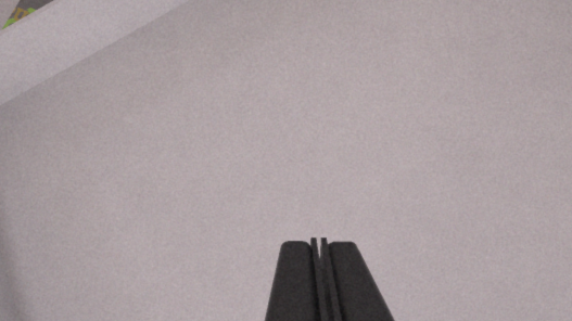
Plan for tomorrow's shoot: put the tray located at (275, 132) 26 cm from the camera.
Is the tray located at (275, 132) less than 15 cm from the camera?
nope
